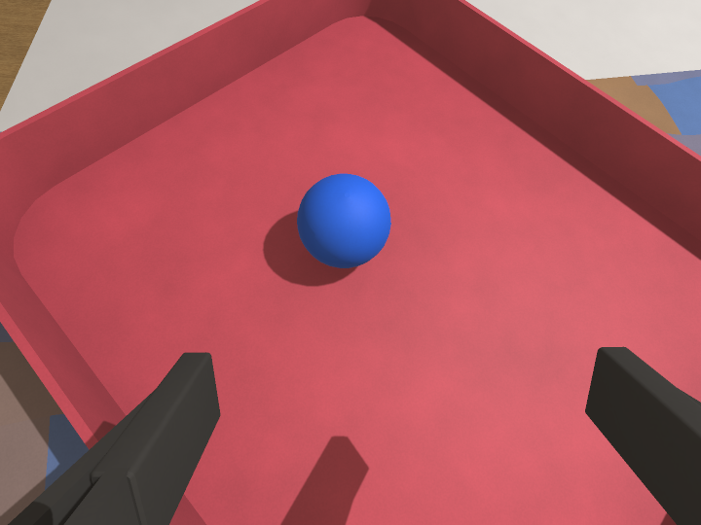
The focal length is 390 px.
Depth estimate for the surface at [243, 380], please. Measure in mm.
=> 169 mm
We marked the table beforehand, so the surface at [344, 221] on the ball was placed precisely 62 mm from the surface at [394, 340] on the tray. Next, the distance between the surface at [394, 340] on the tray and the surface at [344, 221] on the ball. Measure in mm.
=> 62 mm
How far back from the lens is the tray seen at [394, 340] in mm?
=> 181 mm
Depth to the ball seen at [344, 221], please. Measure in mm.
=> 158 mm
